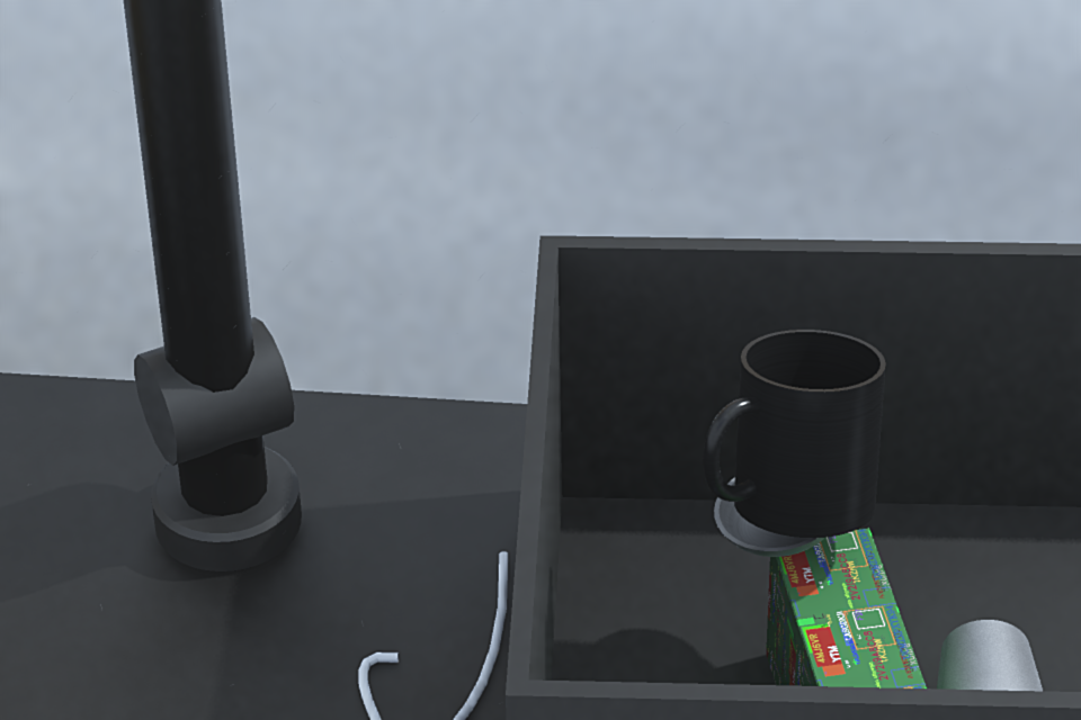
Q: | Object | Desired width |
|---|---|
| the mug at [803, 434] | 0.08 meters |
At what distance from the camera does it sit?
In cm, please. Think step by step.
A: Real size ≈ 10.6 cm
Edges: (710, 426), (880, 438)
Apparent size = √((880 - 710)² + (438 - 426)²) = 170 px
Focal length ≈ 3160 px
Distance from the camera = focal length × real size / apparent size = 3160 × 10.6 / 170 = 197.0 cm
